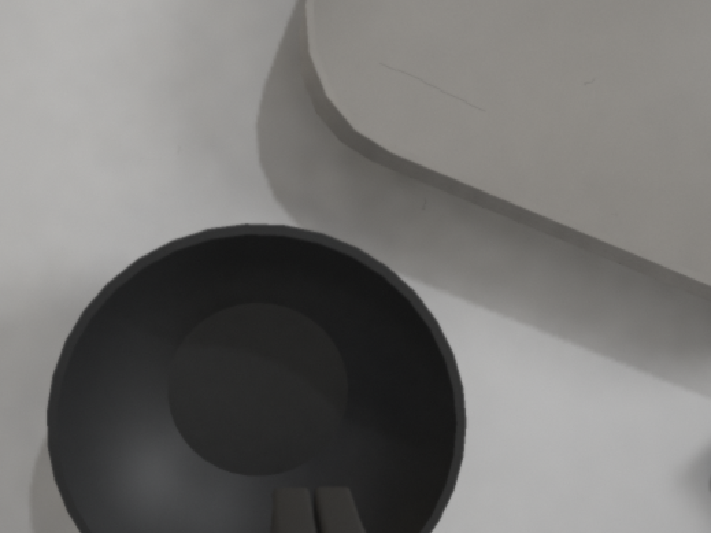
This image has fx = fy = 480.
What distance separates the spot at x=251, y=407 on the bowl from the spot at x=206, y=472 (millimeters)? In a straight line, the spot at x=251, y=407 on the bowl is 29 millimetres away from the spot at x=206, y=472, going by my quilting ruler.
I get 29 millimetres.
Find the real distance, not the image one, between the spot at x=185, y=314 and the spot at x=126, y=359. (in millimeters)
24 millimetres
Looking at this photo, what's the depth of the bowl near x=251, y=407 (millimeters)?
The depth is 173 millimetres.
